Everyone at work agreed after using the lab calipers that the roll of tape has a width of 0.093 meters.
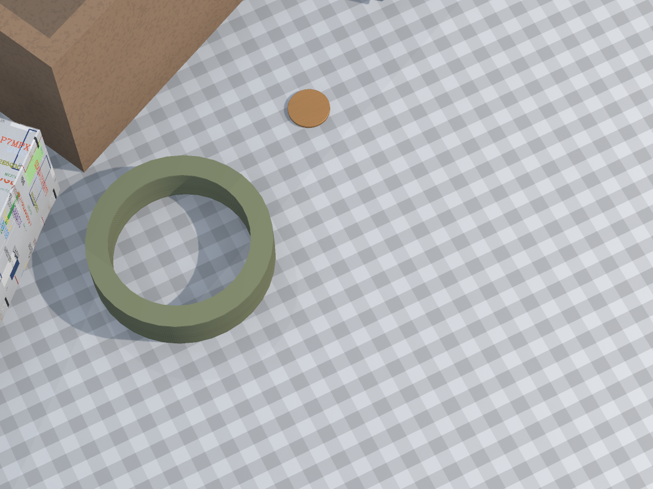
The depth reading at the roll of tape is 1.109 meters.
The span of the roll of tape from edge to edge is 0.093 meters.
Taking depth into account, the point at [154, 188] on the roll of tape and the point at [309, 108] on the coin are 0.094 meters apart.
